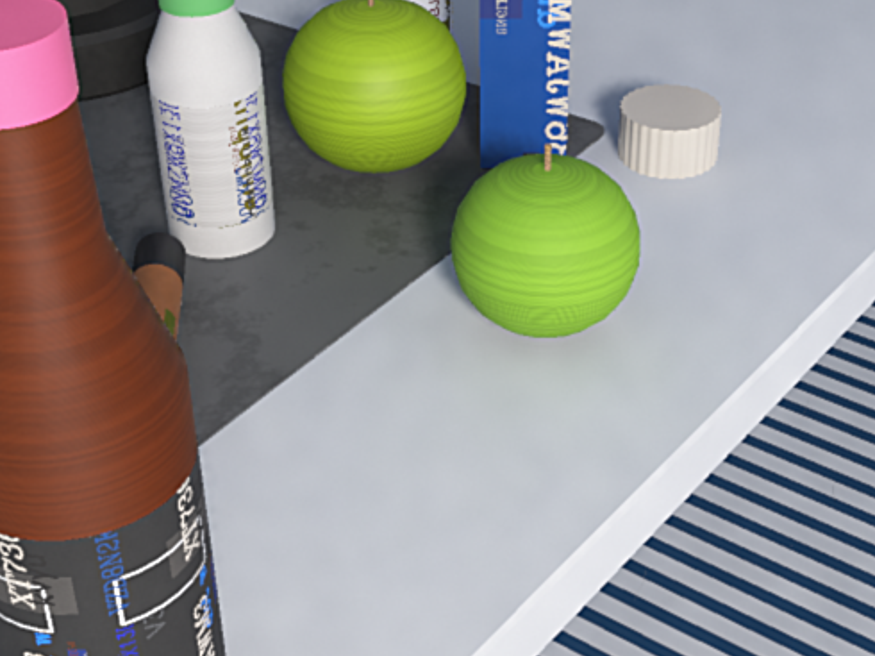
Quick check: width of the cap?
~4.5cm.
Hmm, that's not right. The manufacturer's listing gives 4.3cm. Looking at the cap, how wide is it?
4.3cm.
